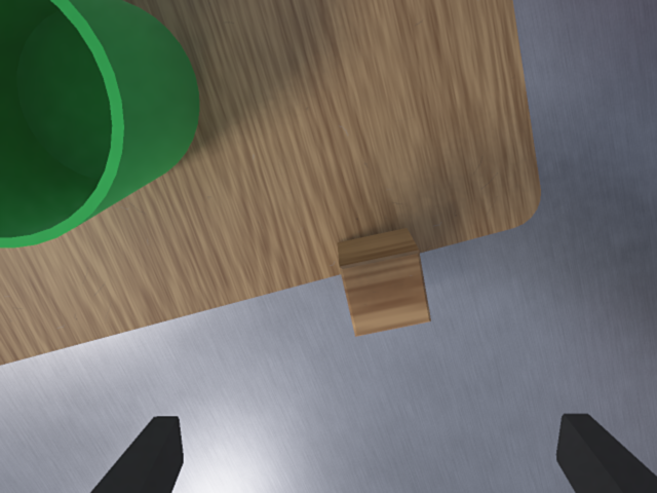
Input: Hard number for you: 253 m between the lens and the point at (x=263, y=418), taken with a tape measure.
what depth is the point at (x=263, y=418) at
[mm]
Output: Roughly 253 mm. The 253 m figure must have the wrong number or unit.
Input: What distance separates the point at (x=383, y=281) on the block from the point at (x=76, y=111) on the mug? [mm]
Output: 141 mm
